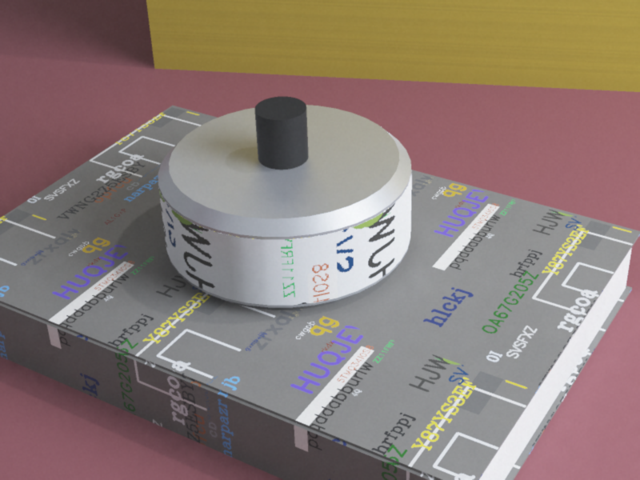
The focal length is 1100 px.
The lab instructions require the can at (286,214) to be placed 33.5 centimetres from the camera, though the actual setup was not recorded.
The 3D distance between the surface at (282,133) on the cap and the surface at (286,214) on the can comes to 3.1 centimetres.
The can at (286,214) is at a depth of 33.9 centimetres.
